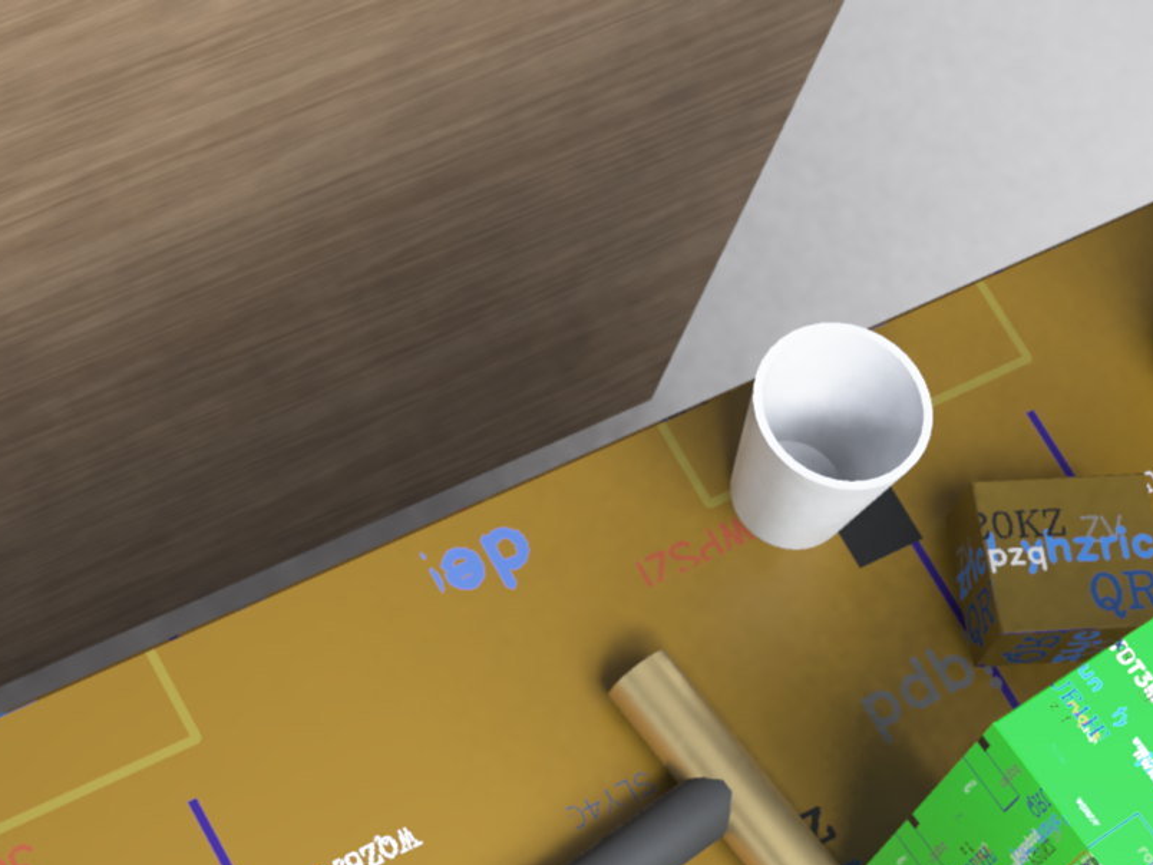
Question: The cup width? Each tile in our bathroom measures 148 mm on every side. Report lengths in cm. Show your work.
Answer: Distance from the camera ≈ 117.1 cm
Edge pixels: (745, 418), (915, 461)
Size in pixels = √((915 - 745)² + (461 - 418)²) = 175 px
Focal length ≈ 3220 px
Physical size = distance from the camera · size in pixels / focal length = 117.1 · 175 / 3220 = 6.4 cm
